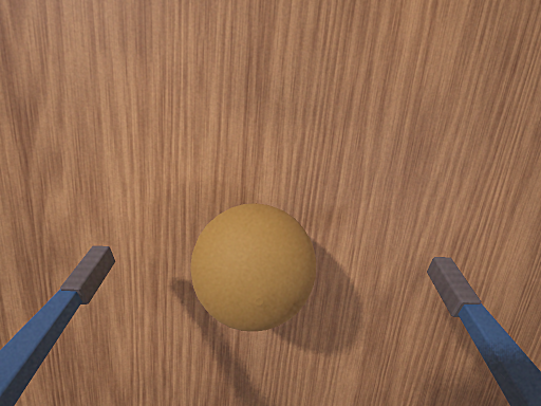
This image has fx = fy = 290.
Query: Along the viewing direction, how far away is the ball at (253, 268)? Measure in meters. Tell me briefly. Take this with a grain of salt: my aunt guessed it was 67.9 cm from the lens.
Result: The range from the camera to the ball at (253, 268) is 0.08 m.
